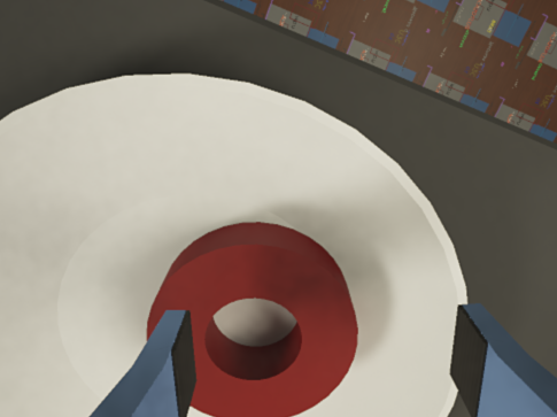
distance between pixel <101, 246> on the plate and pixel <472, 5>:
1.056 m
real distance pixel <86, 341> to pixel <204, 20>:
0.123 m
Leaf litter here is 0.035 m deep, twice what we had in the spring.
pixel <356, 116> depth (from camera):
0.155 m
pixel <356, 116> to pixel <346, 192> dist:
0.027 m
